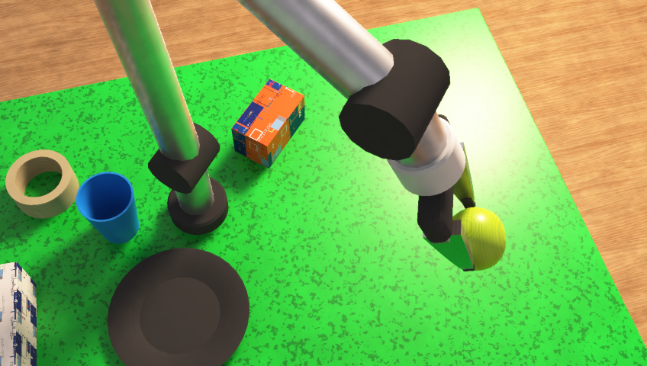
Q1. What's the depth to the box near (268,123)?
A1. ~1.209m

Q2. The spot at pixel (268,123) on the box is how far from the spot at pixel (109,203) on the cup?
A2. ~0.29m

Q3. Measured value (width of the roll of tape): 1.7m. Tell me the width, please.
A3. That 1.7m doesn't fit this picture. I'd estimate 0.101m.

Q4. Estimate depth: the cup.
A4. ~1.177m

